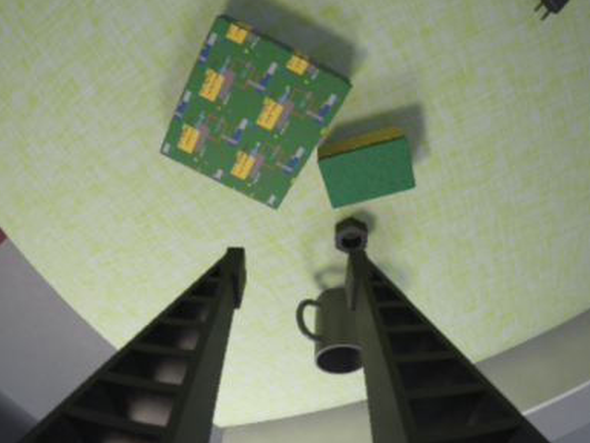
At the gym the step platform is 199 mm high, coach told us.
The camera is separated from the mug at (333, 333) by 443 mm.
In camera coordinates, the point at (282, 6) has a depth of 313 mm.
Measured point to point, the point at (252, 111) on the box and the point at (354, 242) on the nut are 207 mm apart.
